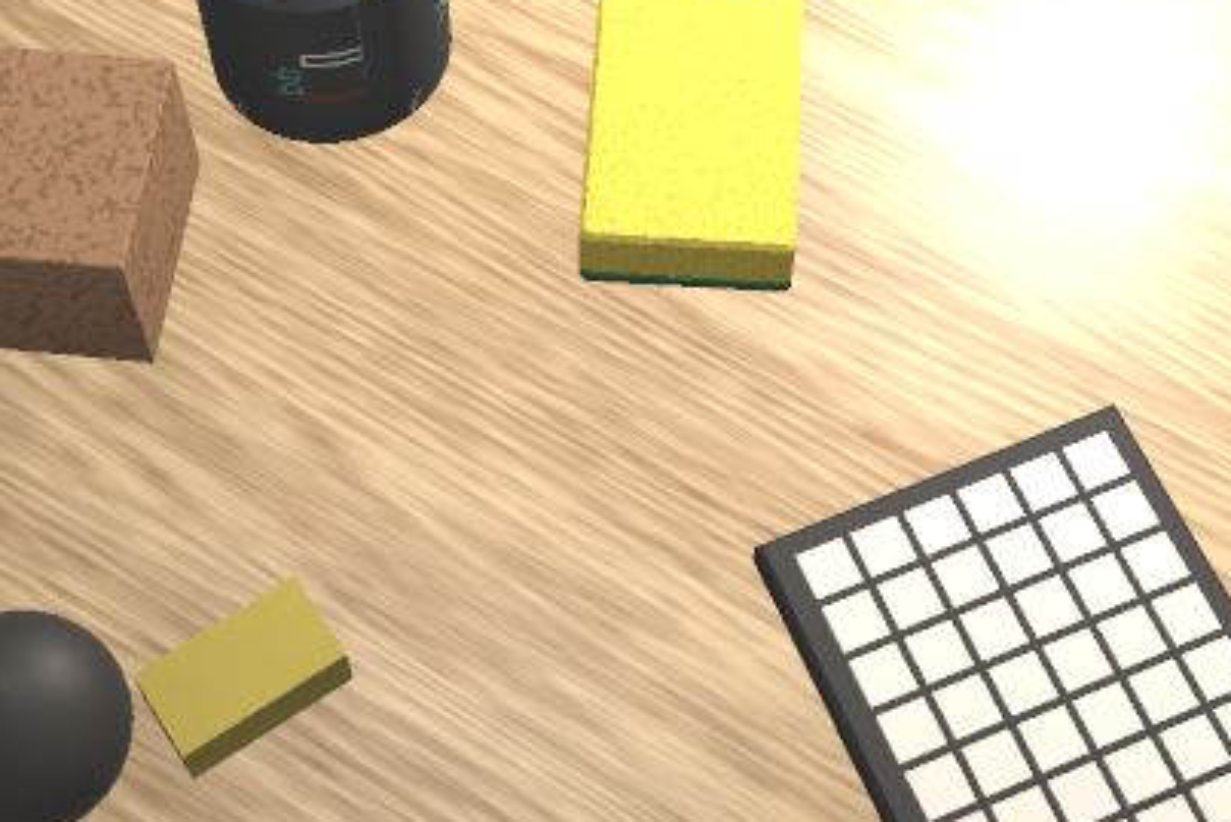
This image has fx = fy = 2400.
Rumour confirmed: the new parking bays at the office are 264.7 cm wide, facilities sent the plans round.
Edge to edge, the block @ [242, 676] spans 3.5 cm.
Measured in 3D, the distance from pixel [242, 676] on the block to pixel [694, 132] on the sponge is 23.8 cm.
